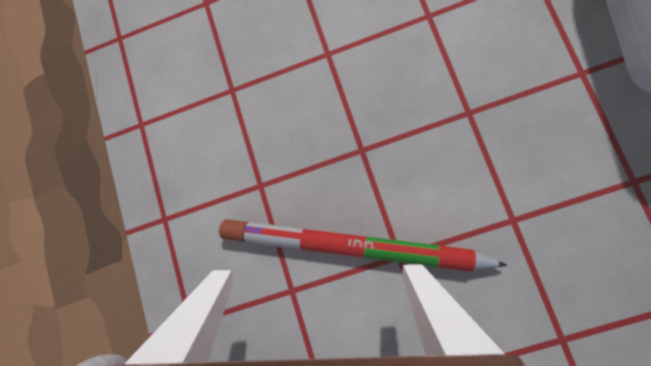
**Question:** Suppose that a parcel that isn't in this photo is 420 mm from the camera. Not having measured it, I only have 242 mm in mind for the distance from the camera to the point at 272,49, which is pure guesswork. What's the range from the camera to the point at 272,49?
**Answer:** 187 mm

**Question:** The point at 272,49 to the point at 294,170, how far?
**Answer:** 68 mm

